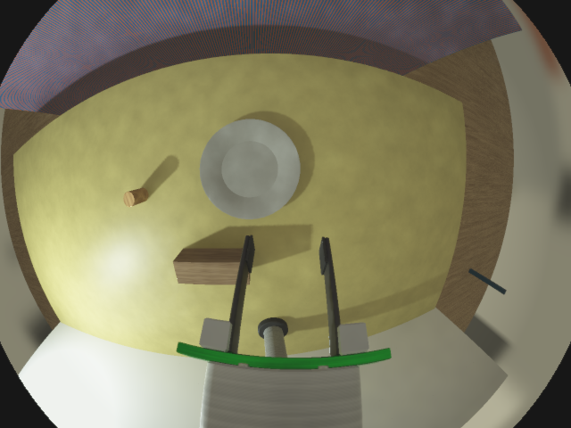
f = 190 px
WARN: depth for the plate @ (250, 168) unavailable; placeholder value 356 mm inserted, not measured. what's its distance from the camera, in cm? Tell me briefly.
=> Estimated at 39.8 centimeters.
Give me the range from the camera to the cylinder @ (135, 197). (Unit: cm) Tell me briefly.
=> It's roughly 32.1 centimeters from the lens.
